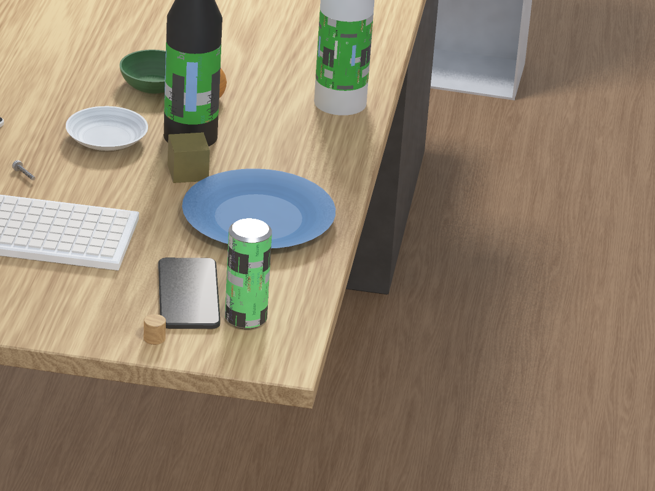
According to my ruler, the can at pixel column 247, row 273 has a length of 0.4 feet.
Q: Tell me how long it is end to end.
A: 0.4 feet
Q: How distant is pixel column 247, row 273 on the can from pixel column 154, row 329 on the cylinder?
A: 0.4 feet
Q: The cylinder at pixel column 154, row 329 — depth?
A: 8.6 feet
